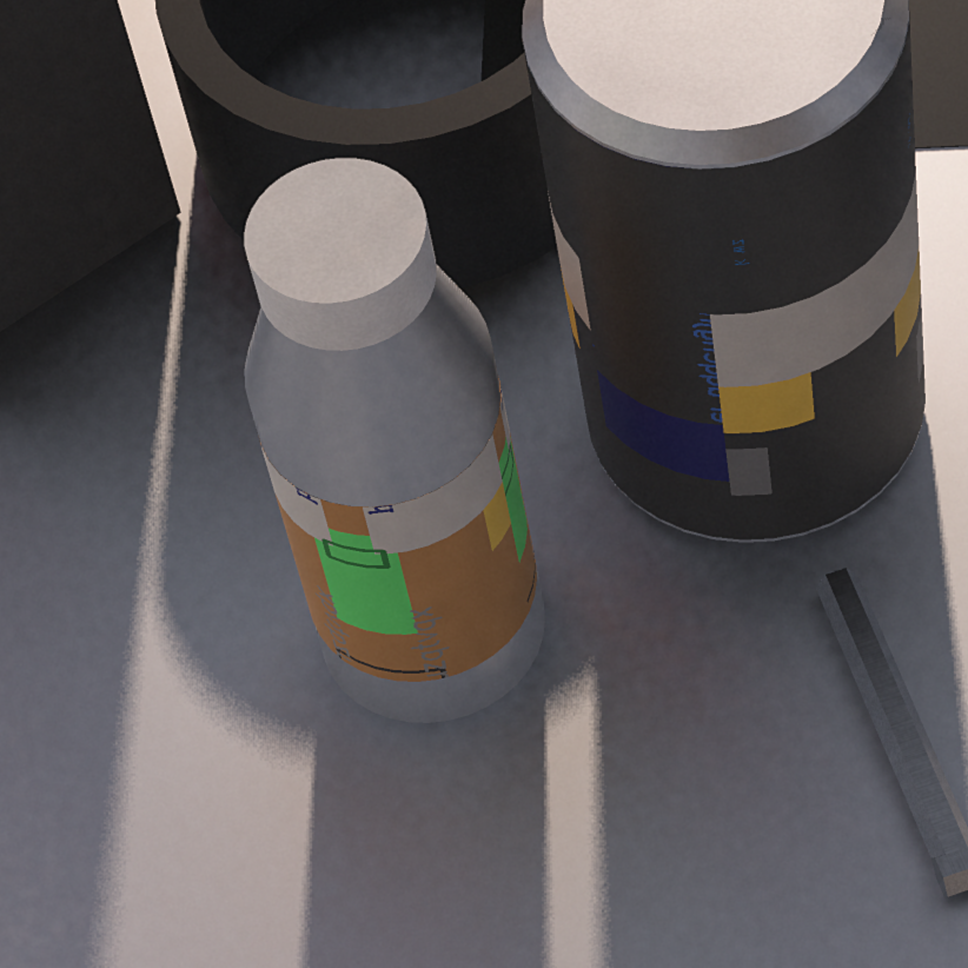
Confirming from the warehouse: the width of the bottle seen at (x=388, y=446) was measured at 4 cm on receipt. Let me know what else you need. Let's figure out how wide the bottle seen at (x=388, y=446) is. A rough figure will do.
4 cm
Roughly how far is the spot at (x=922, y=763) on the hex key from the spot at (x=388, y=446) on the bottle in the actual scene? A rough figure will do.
about 11 cm
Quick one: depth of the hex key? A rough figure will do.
about 65 cm
